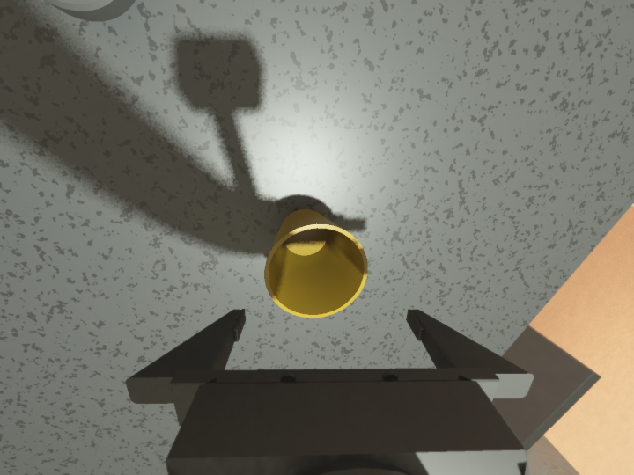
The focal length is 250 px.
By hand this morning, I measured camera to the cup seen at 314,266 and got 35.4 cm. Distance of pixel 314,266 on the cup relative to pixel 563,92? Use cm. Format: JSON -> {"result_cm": 42.9}
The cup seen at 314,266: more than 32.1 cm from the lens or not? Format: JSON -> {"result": true}
